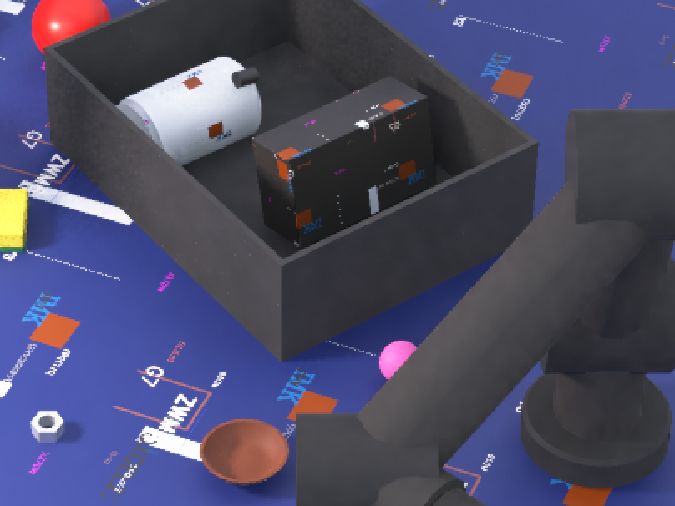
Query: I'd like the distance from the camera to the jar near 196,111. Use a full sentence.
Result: In camera coordinates, the jar near 196,111 has a depth of 8.8 feet.
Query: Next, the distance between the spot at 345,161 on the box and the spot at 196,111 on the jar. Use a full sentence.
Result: The spot at 345,161 on the box and the spot at 196,111 on the jar are 0.6 feet apart.
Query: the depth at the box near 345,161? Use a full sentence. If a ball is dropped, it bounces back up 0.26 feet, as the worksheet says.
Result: The box near 345,161 has a depth from the camera of 8.5 feet.
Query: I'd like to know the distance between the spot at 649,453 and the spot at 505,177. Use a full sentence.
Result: From the spot at 649,453 to the spot at 505,177 it is 1.1 feet.
